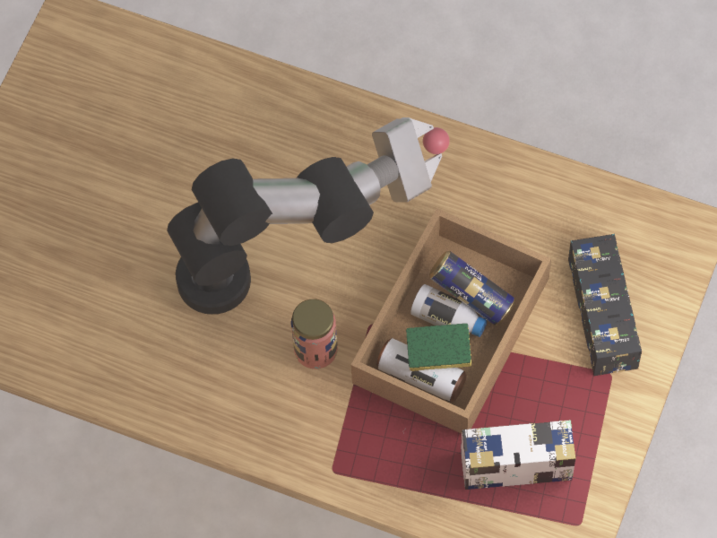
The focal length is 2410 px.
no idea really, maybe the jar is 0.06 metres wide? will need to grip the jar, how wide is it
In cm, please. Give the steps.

Depth ≈ 369.7 cm
Opposite edges: (292, 335), (335, 332)
Size in pixels = √((335 - 292)² + (335 - 332)²) = 43 px
Actual size = depth · size in pixels / focal length = 369.7 · 43 / 2410 = 6.6 cm
